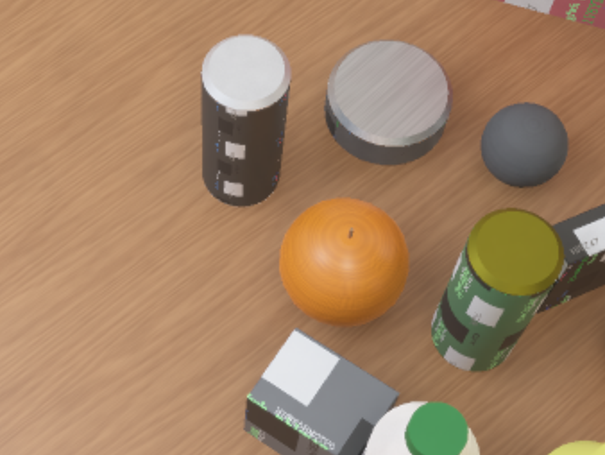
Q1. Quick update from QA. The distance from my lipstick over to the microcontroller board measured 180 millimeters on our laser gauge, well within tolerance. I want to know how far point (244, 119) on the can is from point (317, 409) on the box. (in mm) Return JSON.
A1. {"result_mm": 174}

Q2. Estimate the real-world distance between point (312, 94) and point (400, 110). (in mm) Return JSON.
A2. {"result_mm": 74}

